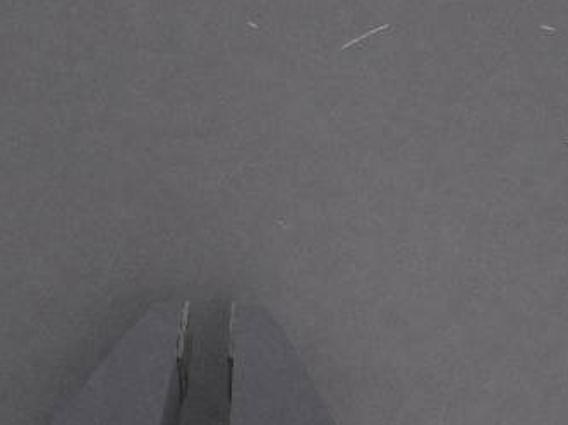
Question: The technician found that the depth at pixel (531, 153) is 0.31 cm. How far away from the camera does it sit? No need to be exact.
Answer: I think there's been a mix-up: it looks like 19 cm, not 0.31 cm.

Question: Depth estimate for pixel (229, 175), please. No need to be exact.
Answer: approximately 18 cm

